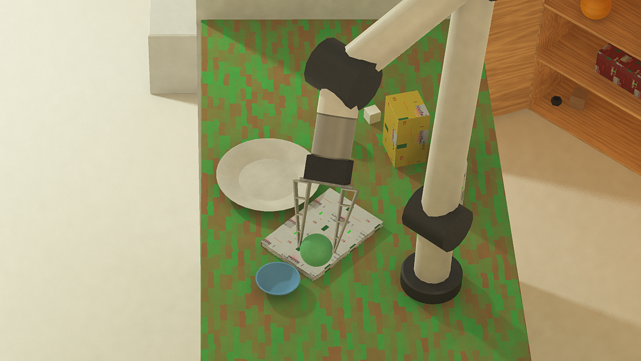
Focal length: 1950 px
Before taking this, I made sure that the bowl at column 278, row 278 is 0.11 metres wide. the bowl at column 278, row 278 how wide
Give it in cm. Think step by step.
True size = 11.0 cm (your figure)
Answer: 11.0 cm
